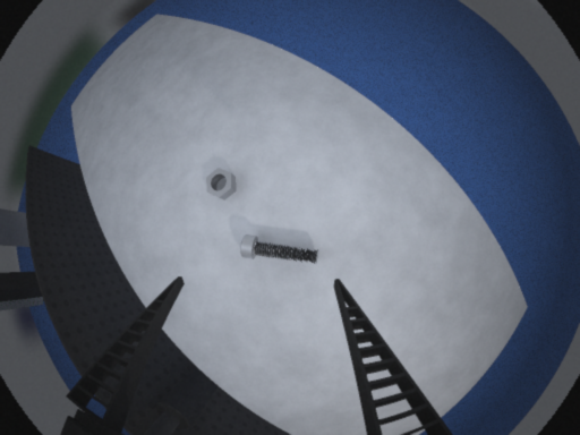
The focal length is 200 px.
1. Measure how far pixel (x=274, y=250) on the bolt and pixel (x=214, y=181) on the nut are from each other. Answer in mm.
134 mm
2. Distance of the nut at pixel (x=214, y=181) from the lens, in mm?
283 mm
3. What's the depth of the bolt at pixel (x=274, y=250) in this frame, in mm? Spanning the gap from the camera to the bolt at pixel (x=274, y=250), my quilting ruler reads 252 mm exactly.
252 mm
